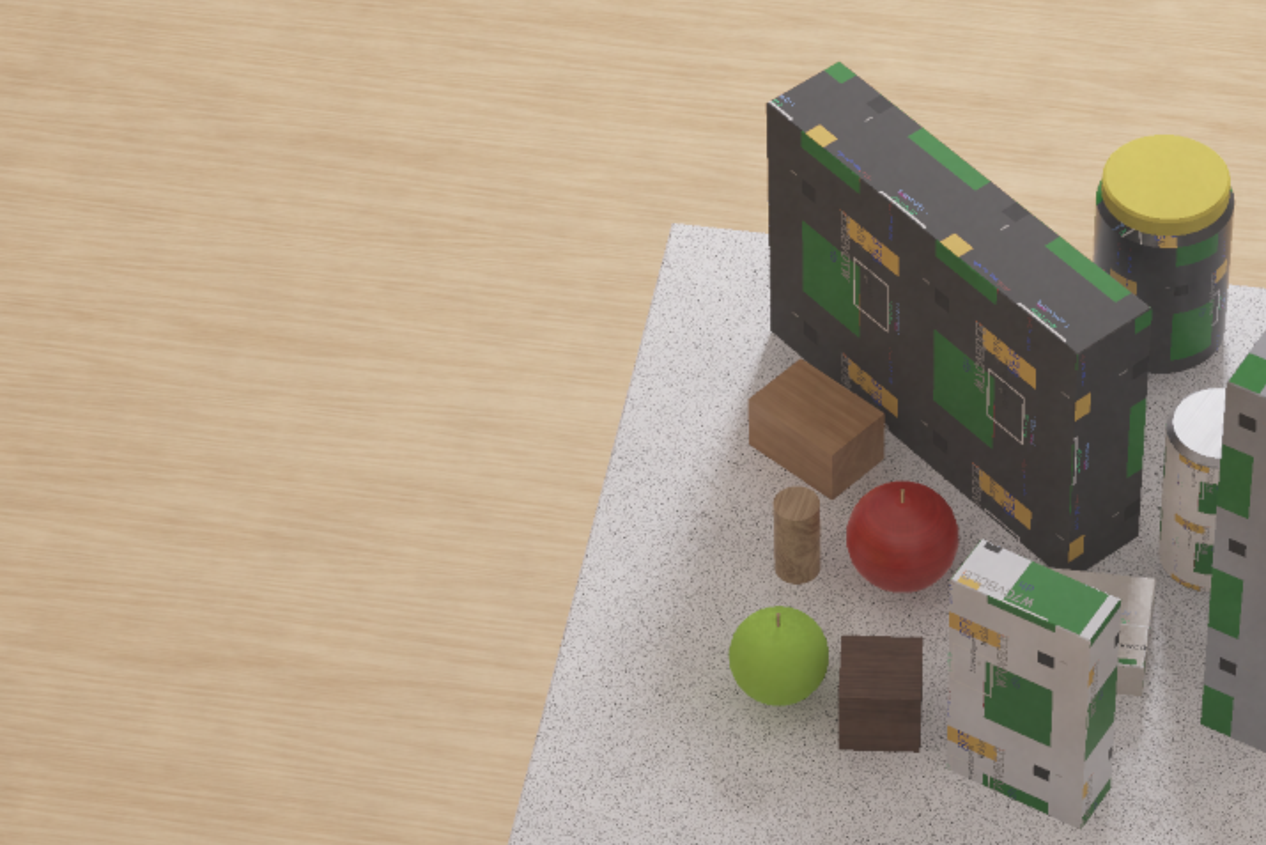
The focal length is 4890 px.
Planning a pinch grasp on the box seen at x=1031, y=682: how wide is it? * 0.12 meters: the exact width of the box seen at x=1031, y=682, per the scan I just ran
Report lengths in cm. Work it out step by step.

Physical span ≈ 12.0 cm (your figure)
So the width is 12.0 cm.
